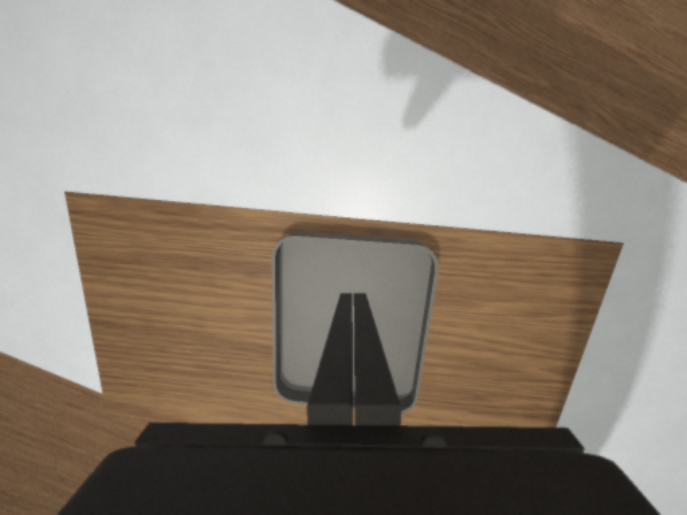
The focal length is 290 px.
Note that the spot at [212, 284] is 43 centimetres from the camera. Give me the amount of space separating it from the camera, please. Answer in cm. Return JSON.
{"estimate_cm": 43}

